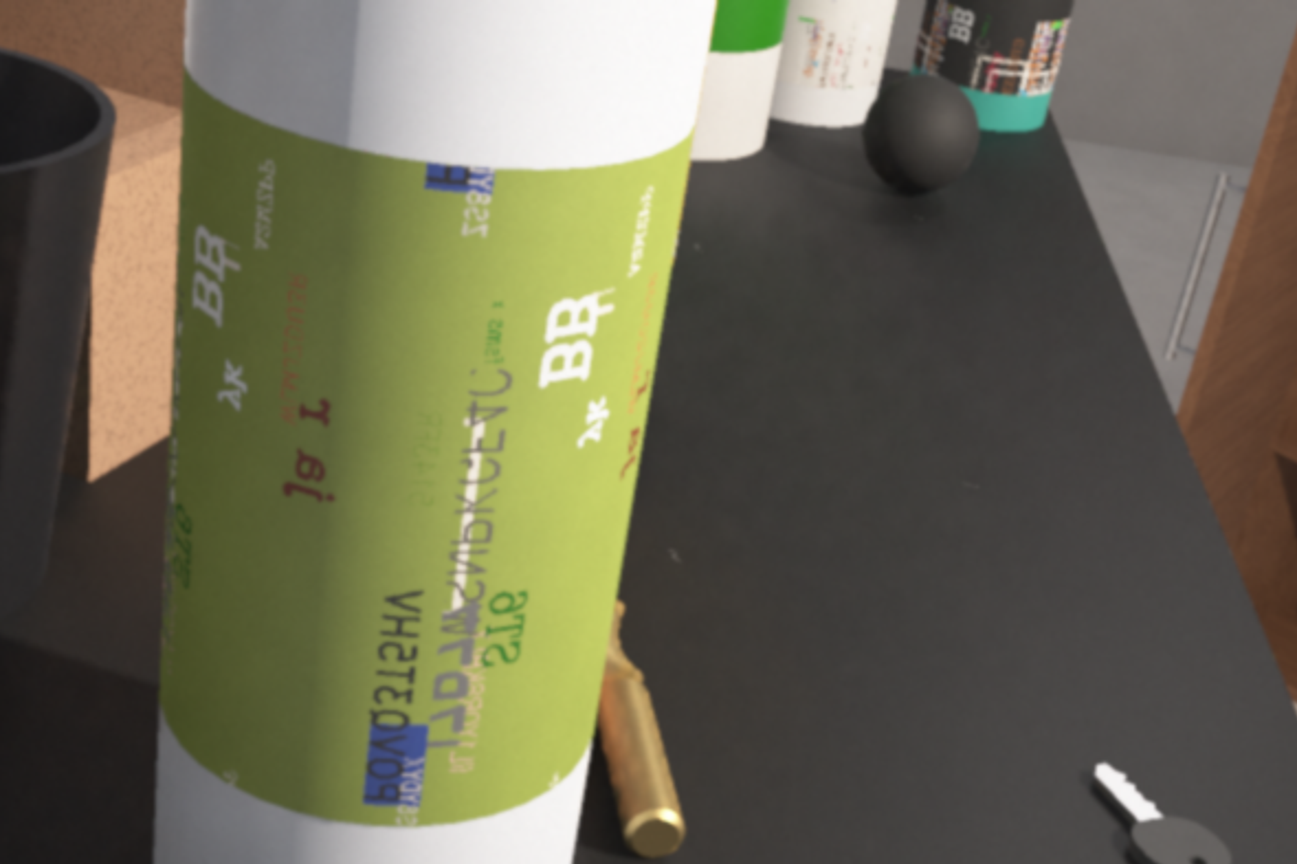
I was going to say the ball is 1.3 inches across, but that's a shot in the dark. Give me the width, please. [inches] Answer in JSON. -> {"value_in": 1.6}
